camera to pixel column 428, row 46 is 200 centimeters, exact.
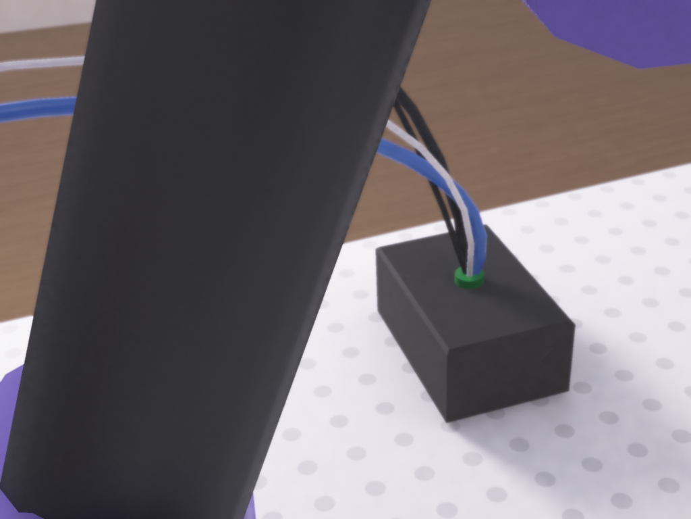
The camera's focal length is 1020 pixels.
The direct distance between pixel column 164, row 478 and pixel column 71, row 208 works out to 5 centimeters.
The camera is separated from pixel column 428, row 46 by 200 centimeters.
